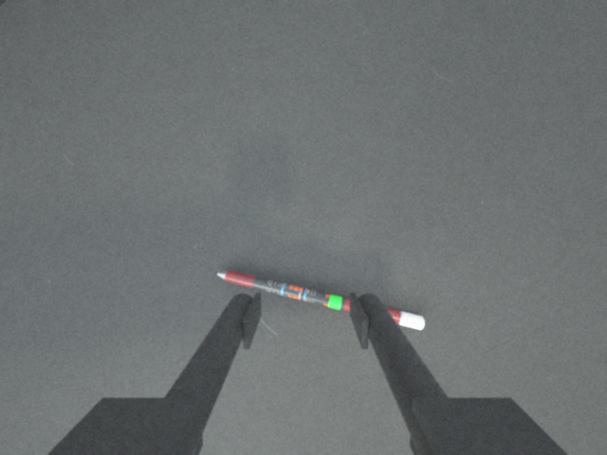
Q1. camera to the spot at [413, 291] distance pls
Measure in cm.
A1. 14.9 cm

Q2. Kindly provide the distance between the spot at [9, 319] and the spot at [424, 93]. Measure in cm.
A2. 34.5 cm

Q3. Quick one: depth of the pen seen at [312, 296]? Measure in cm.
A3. 14.8 cm

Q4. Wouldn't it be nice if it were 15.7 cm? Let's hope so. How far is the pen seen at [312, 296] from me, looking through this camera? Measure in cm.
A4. 14.8 cm

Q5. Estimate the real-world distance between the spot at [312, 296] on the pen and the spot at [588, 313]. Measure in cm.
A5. 15.3 cm

